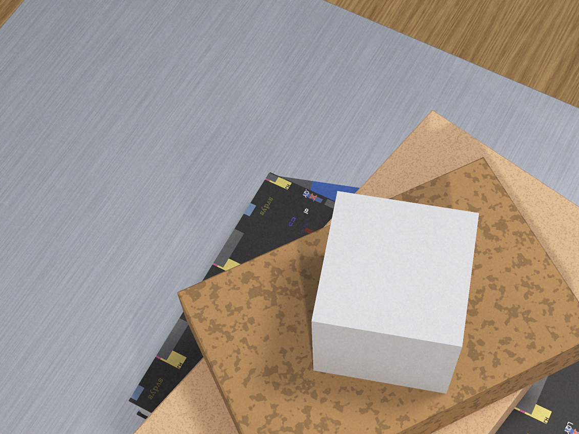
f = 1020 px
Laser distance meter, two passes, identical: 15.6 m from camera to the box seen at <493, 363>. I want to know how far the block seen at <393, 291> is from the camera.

14 inches.

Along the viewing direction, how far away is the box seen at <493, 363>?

That 15.6 m doesn't fit this picture. I'd estimate 15.6 inches.

